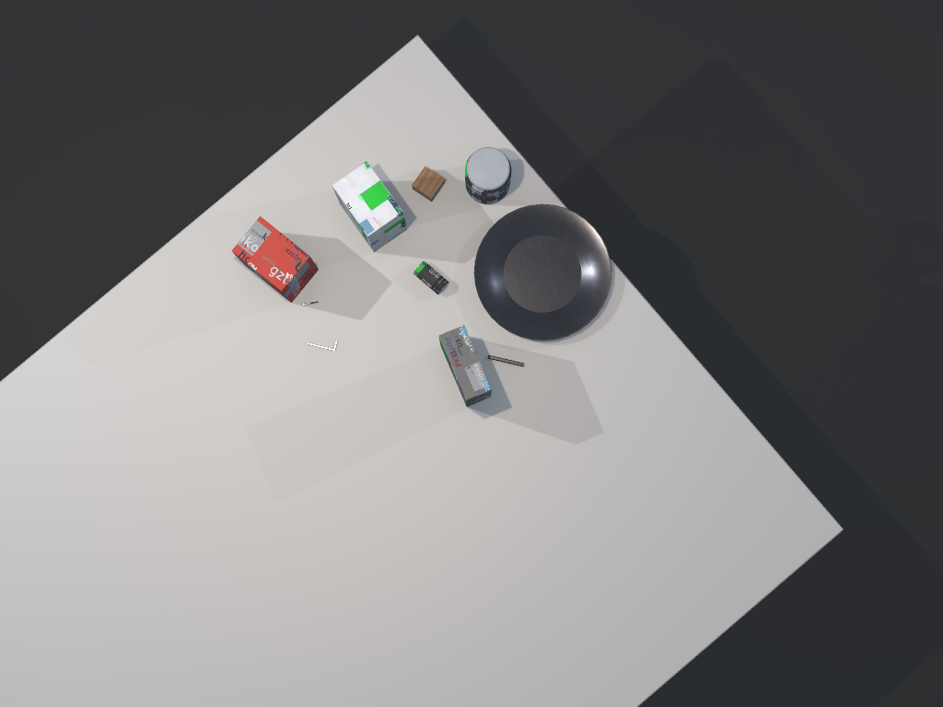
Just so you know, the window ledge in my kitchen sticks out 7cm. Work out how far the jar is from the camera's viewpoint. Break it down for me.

True size: about 6.6 cm
Edges: (465, 175), (510, 175)
Apparent size = 510 - 465 = 45 px
Focal length: about 1950 px
Distance from the camera = focal length * true size / apparent size = 1950 * 6.6 / 45 = 286.0 cm
